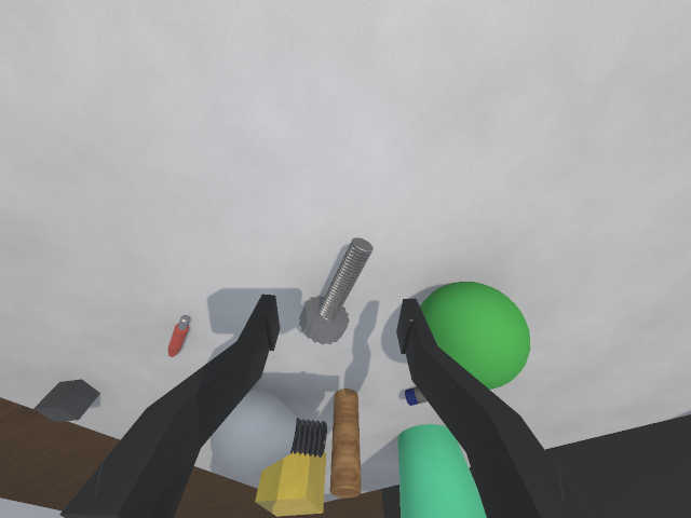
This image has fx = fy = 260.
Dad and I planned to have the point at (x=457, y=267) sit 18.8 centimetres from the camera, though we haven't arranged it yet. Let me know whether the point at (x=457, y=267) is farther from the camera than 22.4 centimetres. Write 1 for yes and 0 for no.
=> 0
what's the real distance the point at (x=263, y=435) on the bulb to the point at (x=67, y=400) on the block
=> 16.9 centimetres.
